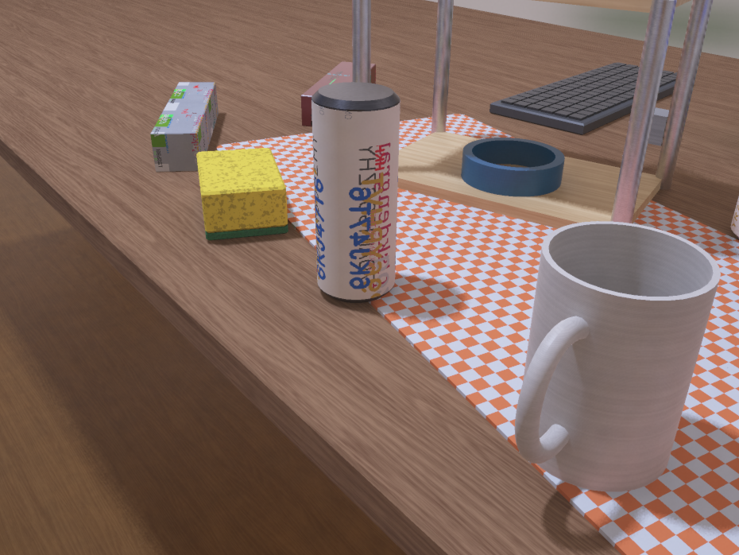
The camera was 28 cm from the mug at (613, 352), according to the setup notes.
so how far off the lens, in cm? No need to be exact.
28 cm
